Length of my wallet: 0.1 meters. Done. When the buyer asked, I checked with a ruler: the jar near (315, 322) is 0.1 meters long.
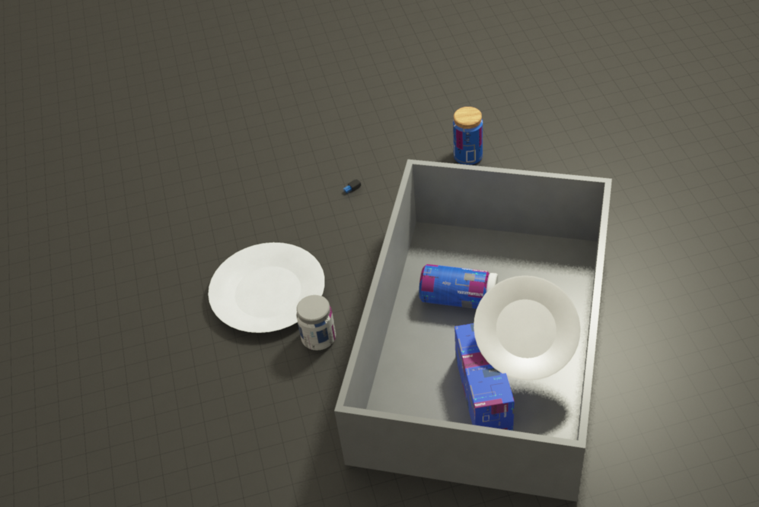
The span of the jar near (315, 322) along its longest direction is 0.1 meters.
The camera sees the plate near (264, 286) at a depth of 1.9 meters.
